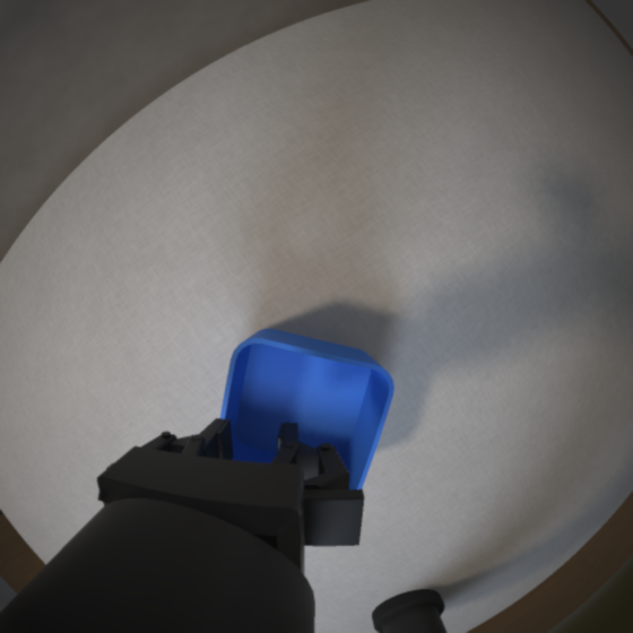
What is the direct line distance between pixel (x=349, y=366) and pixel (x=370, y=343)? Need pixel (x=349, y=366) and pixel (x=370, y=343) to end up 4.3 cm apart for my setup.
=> 2.3 cm
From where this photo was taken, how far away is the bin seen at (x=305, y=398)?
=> 22.4 cm
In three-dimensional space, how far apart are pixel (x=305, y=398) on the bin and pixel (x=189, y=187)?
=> 18.7 cm
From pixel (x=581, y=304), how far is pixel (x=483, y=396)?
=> 15 cm
